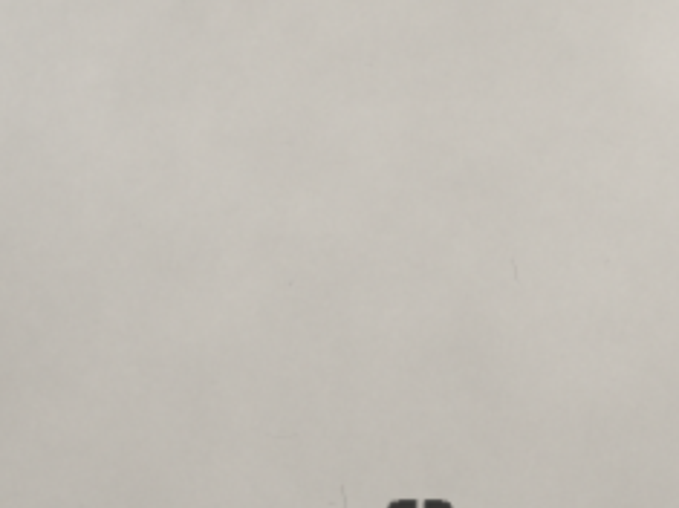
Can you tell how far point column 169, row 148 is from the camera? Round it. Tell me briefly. Maybe 0.32 m.
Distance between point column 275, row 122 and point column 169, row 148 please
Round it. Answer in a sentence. My estimate is 0.05 m.
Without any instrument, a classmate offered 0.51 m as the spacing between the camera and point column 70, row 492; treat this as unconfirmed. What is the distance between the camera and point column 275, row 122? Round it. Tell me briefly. Maybe 0.31 m.
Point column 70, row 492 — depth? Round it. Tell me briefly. Close to 0.31 m.
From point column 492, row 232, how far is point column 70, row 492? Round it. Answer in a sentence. That's roughly 0.19 m.
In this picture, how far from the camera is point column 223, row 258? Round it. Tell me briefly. Looks like 0.3 m.
